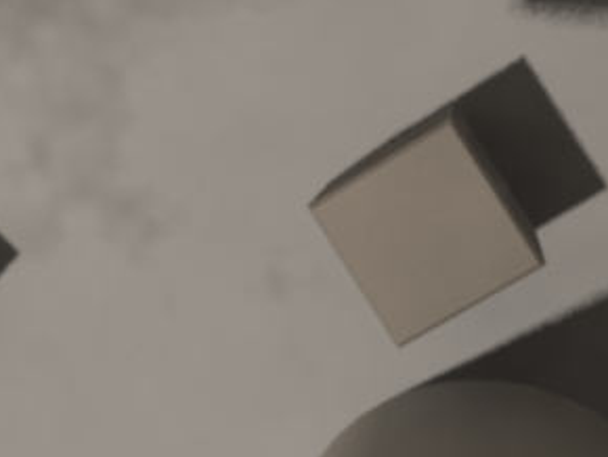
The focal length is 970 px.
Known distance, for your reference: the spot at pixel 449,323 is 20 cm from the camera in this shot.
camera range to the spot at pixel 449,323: 20 cm
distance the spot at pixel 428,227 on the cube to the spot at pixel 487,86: 3.8 cm
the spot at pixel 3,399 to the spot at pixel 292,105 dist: 9.4 cm
